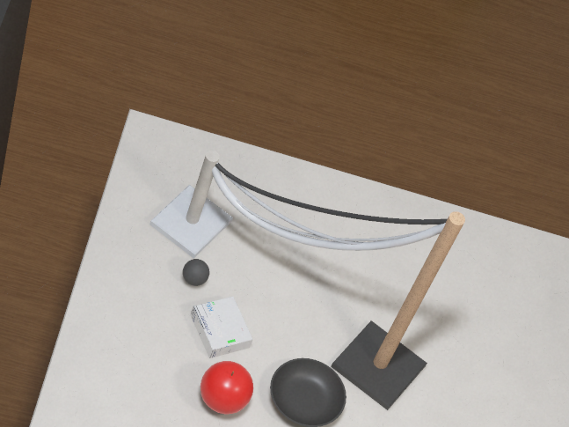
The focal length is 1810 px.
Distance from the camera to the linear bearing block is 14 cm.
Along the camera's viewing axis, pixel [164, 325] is 281 cm out.
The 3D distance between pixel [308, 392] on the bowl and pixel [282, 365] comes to 6 cm.
